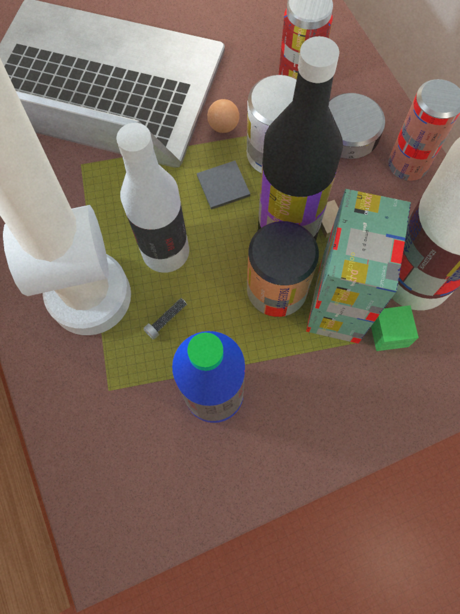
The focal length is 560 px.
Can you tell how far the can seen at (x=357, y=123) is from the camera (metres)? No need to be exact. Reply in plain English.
The distance from the camera to the can seen at (x=357, y=123) is 0.73 m.
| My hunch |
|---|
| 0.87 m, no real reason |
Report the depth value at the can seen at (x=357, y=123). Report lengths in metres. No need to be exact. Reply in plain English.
Seen from the camera, the can seen at (x=357, y=123) lies at a depth of 0.73 m.
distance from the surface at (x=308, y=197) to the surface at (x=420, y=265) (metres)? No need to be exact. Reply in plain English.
The 3D distance between the surface at (x=308, y=197) and the surface at (x=420, y=265) comes to 0.14 m.
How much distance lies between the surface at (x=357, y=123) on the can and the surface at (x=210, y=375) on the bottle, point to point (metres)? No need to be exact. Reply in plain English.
From the surface at (x=357, y=123) on the can to the surface at (x=210, y=375) on the bottle it is 0.42 m.
